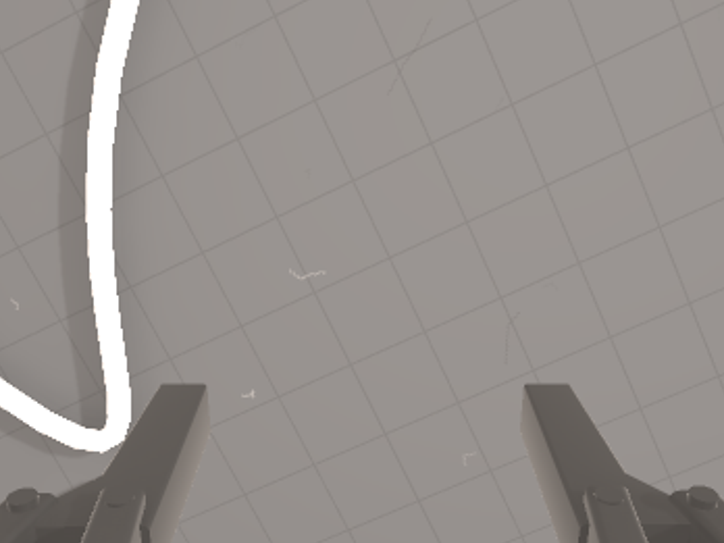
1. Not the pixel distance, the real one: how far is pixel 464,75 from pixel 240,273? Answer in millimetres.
85 millimeters
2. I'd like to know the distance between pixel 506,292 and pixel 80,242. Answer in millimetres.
125 millimeters
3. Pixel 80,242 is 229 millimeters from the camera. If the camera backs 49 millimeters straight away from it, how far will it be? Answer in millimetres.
278 millimeters
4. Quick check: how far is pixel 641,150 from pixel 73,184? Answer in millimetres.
161 millimeters
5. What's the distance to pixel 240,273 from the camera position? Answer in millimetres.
228 millimeters
